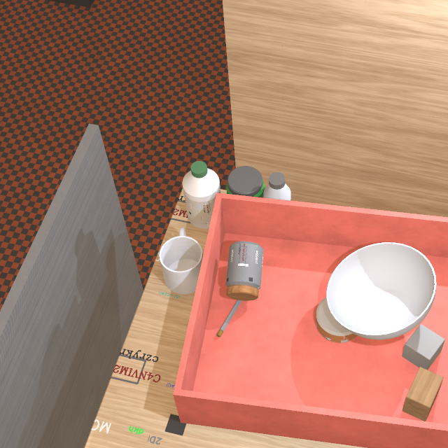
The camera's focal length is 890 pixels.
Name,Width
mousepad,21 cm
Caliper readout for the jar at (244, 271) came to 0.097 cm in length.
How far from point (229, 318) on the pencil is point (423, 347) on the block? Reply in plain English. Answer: About 35 cm, straight-line.
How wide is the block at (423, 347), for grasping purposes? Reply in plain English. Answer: Just about 5 cm.
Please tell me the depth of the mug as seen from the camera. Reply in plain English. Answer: I'd say 169 cm.
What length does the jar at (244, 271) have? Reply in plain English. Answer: 0.097 cm can't be right. It looks like about 11 cm.
